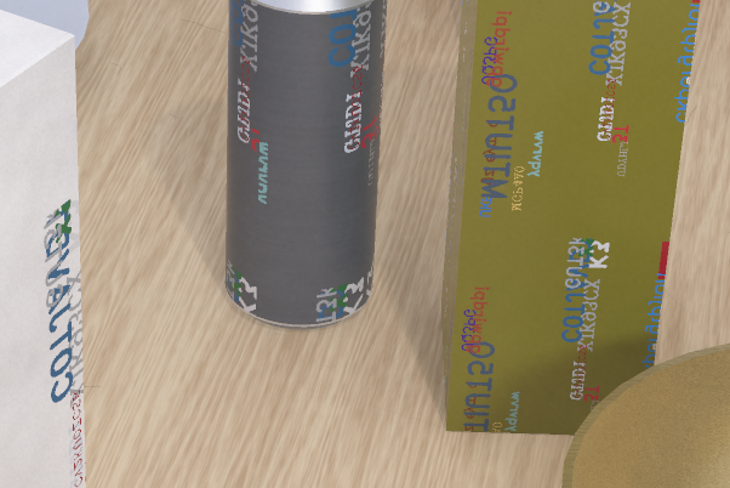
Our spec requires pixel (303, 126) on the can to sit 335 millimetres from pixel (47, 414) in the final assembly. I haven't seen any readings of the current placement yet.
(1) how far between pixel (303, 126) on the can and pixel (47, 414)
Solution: 199 millimetres
